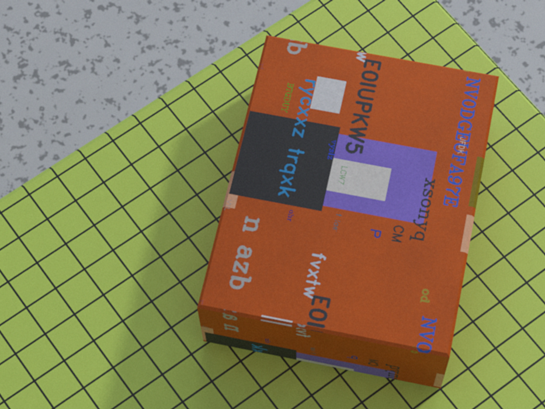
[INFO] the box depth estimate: 382 millimeters
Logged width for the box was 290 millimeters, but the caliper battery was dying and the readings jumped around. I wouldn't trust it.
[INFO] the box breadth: 66 millimeters
